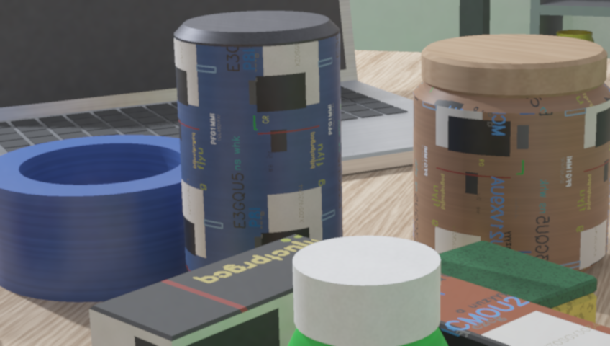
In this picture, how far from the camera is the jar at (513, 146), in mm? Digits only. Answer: 511
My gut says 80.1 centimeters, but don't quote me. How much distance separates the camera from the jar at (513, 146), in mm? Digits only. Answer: 511
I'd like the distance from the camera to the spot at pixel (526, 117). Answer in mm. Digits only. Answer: 508
